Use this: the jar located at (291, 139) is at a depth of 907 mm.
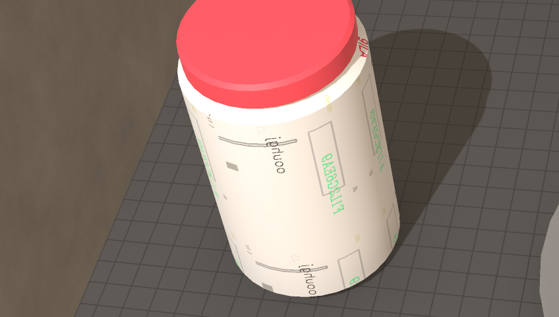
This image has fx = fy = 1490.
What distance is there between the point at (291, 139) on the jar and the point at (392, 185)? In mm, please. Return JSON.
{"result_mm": 133}
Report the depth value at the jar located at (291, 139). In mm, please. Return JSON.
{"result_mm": 907}
